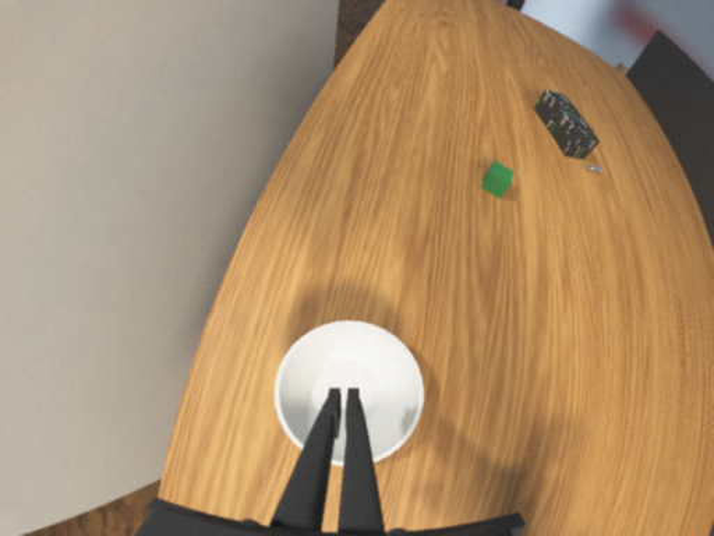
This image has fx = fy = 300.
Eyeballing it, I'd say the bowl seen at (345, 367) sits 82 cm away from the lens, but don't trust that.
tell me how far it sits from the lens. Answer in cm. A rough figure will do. 23
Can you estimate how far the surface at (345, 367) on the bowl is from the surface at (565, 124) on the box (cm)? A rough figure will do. 48
